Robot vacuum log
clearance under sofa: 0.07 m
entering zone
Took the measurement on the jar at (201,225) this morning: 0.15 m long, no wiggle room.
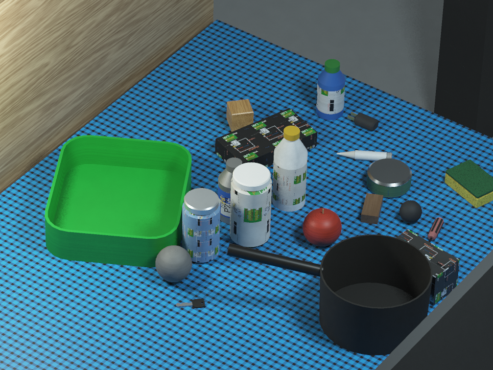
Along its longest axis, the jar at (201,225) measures 0.15 m.
